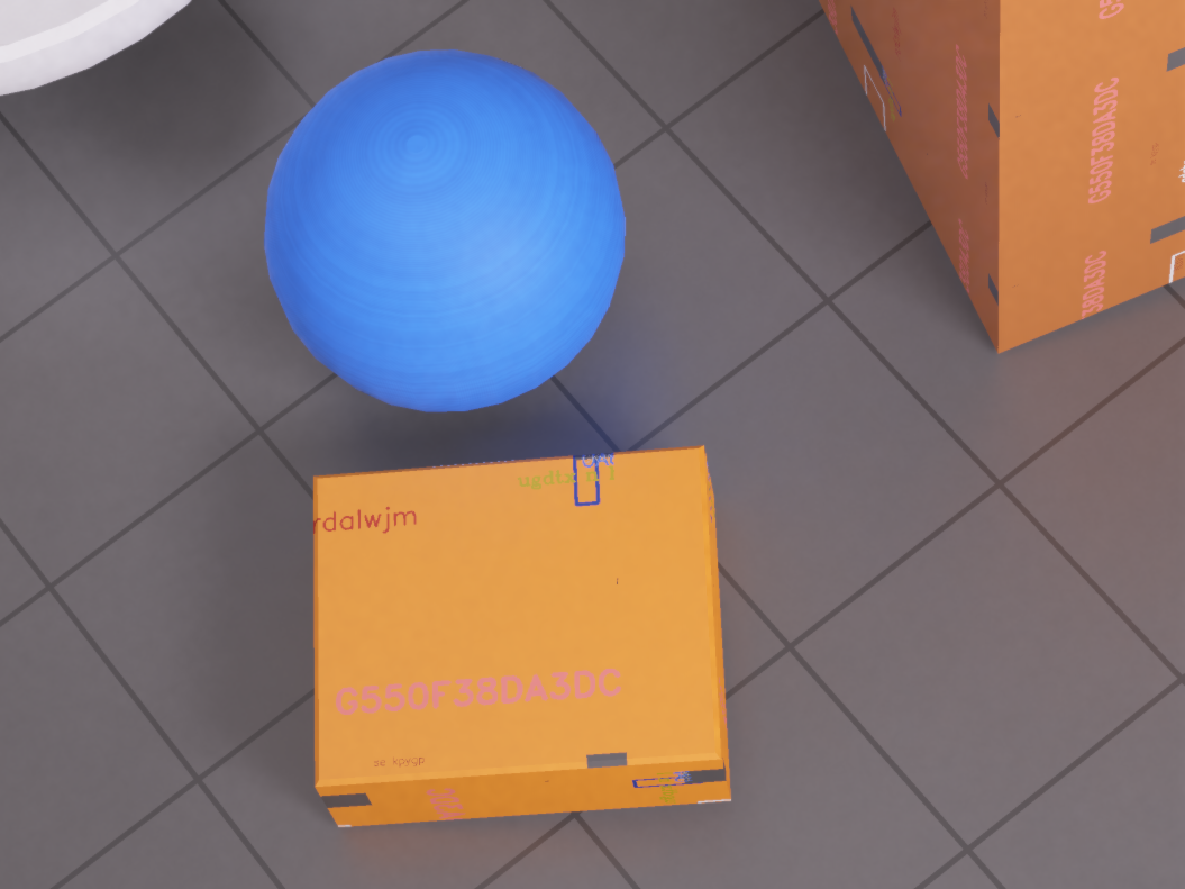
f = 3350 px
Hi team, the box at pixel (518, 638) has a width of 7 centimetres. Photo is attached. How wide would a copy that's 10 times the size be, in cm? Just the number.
70
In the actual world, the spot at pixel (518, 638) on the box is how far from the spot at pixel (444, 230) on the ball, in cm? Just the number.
7.1
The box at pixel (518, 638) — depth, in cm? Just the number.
57.3
